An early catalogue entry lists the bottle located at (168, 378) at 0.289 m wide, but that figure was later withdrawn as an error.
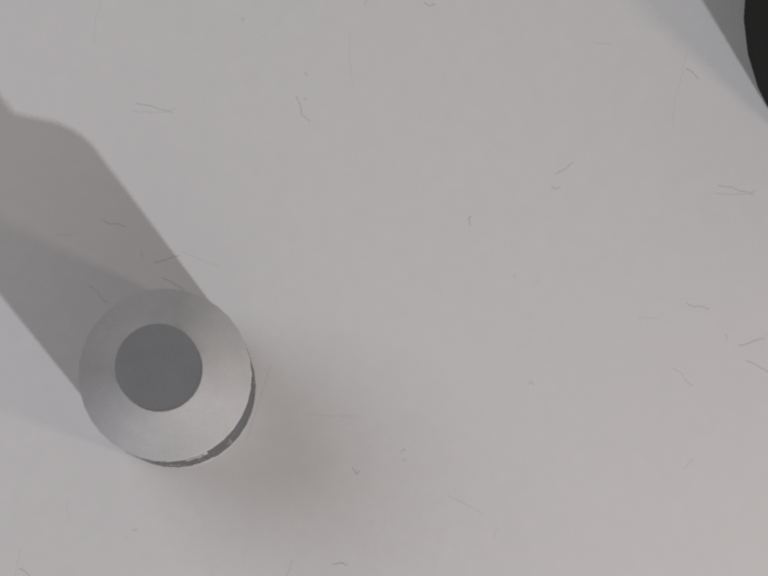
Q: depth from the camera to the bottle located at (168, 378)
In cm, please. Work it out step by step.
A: True size ≈ 6.2 cm
Edge pixels: (83, 404), (248, 355)
Size in the image = √((248 - 83)² + (404 - 355)²) = 172 px
Focal length ≈ 2590 px
Depth = focal length · true size / size in the image = 2590 · 6.2 / 172 = 93.4 cm
